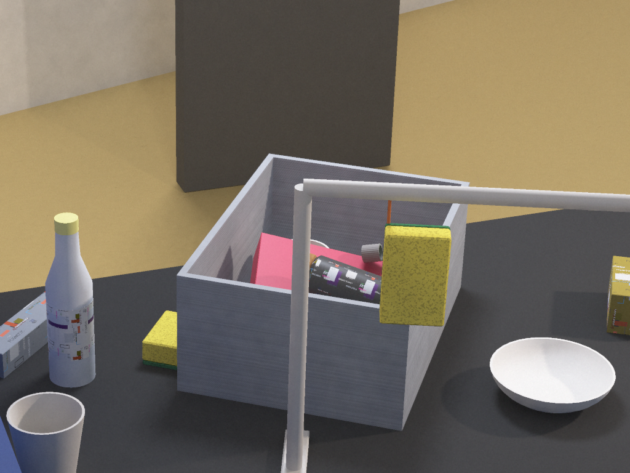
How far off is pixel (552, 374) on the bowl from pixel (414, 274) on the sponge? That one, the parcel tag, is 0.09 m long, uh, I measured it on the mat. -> 0.46 m.
